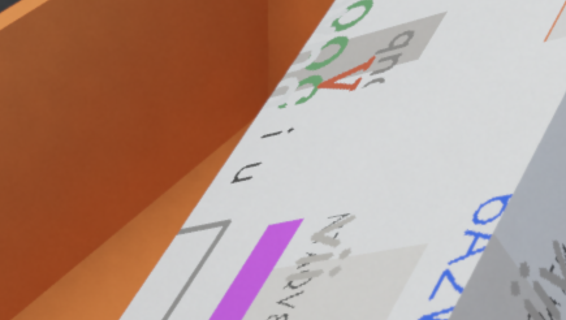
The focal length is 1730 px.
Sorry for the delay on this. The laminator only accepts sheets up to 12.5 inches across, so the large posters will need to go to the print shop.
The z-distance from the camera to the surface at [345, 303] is 11 inches.
